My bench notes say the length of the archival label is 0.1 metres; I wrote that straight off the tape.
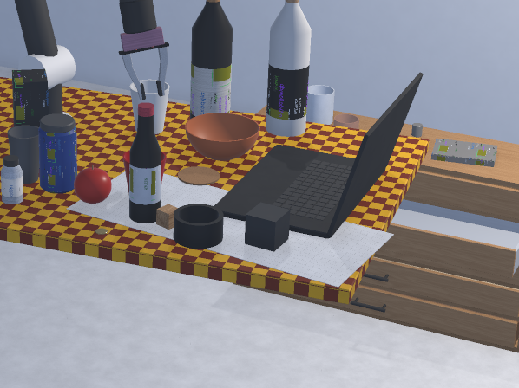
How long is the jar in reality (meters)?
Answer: 0.16 metres.
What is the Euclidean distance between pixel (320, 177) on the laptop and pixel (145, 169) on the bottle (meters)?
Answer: 0.42 metres.
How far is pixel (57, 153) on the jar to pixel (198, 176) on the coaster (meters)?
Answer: 0.31 metres.
